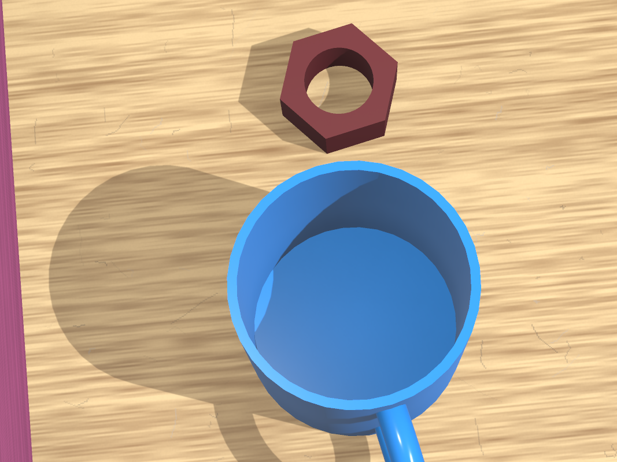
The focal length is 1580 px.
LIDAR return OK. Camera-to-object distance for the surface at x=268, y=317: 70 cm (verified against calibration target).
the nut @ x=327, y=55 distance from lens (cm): 71
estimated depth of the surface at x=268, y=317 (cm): 70
